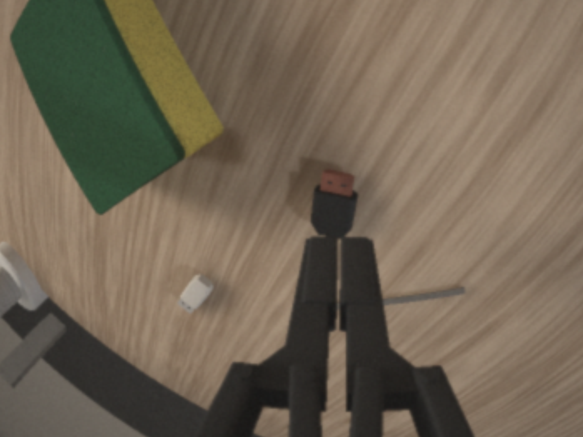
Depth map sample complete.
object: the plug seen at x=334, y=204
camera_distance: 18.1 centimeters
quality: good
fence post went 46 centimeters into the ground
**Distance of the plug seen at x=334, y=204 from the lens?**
18.1 centimeters

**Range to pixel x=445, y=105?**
14.8 centimeters

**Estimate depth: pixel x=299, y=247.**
21.8 centimeters

